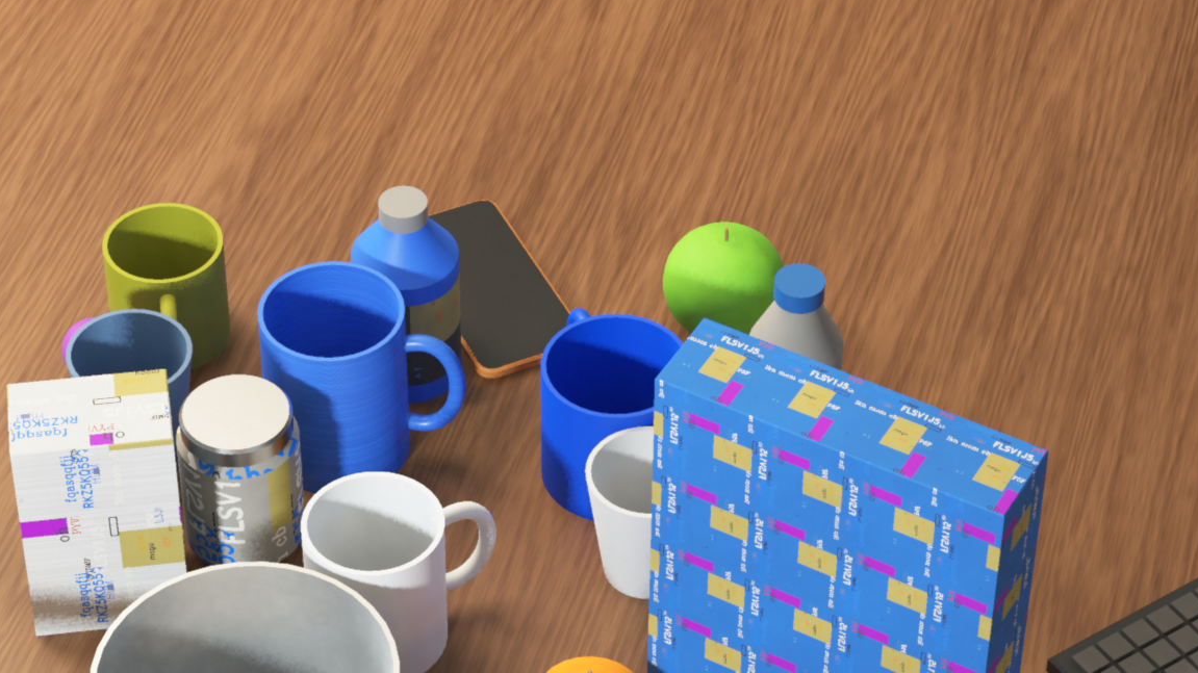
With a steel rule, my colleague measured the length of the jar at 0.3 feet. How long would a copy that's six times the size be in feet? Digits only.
1.8
